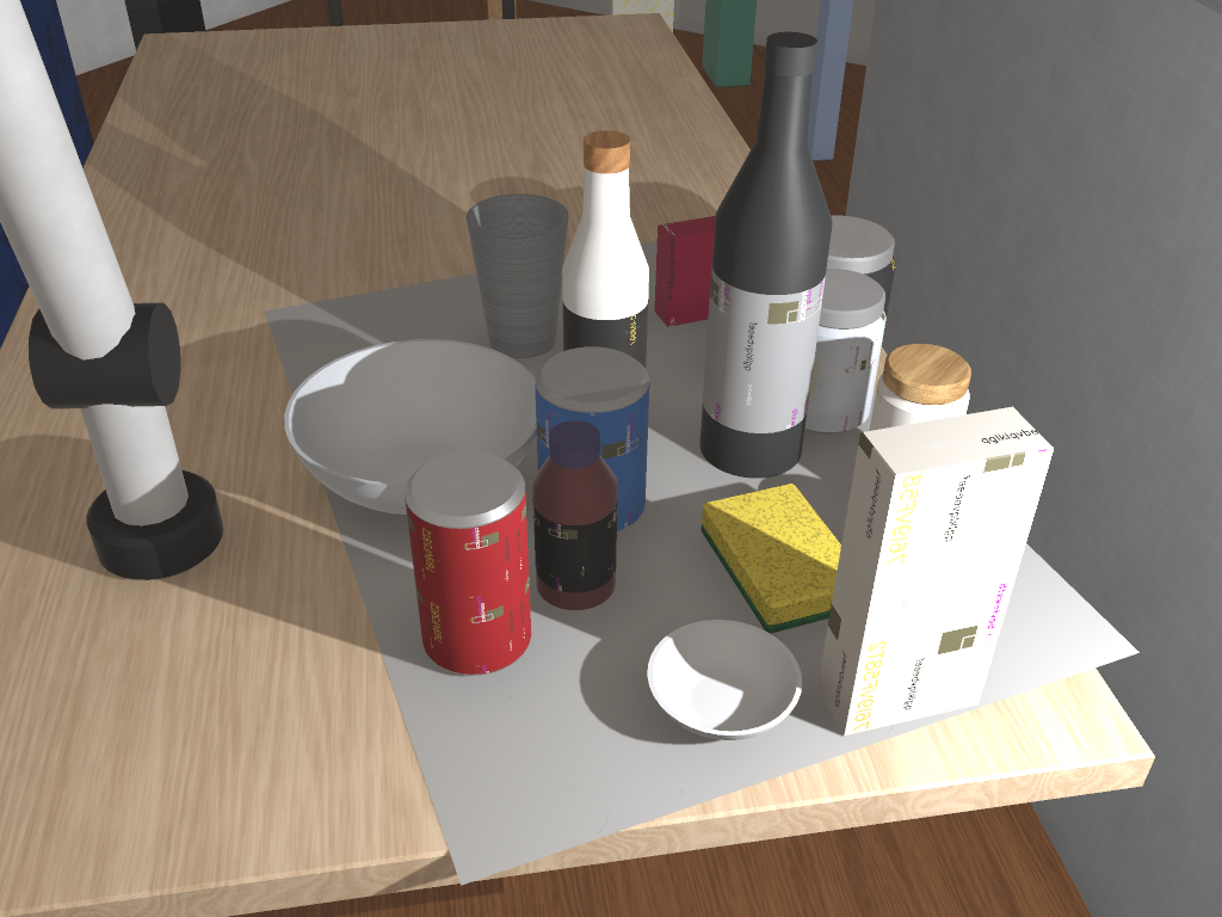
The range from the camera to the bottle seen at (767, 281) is 0.76 m.
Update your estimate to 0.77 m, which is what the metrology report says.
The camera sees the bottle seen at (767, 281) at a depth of 0.77 m.
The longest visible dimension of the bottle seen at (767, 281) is 0.31 m.
